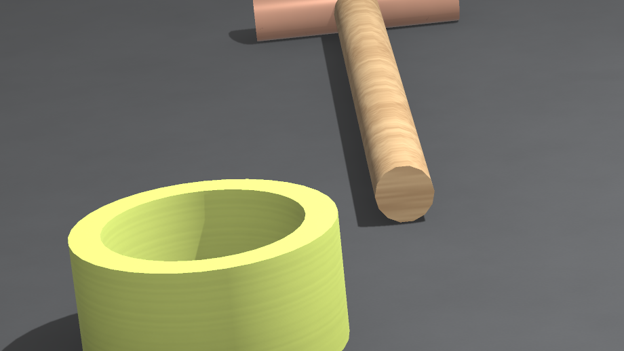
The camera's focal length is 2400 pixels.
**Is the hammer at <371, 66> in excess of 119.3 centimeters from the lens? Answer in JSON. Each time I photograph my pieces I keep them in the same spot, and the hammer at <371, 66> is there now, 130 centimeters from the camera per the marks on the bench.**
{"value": true}

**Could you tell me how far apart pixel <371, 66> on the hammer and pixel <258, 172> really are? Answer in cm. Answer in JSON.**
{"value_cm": 10.2}

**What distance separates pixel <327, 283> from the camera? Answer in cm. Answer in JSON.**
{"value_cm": 98.6}

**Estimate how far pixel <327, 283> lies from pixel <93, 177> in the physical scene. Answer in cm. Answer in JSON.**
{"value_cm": 30}

